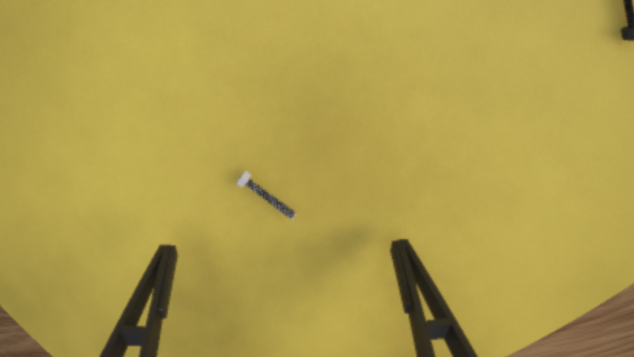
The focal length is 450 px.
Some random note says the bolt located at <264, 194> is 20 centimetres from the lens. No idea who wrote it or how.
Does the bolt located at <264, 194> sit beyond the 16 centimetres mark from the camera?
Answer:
nope
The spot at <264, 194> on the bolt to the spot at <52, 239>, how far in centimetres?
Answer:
10
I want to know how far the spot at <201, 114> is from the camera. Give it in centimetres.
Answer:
13
